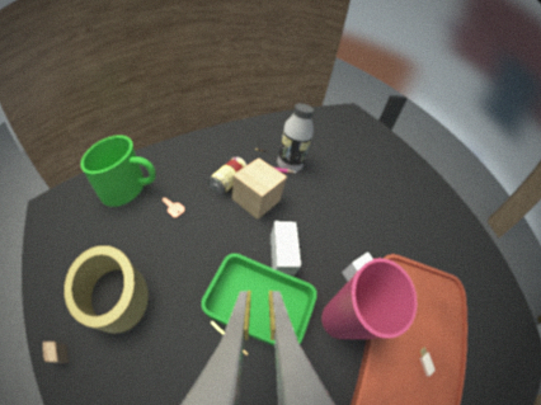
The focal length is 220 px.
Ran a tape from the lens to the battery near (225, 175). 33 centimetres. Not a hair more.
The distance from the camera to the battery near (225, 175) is 33 centimetres.
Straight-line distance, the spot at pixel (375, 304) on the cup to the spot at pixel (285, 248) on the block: 13.1 centimetres.
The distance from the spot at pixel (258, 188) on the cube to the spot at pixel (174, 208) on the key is 13.1 centimetres.
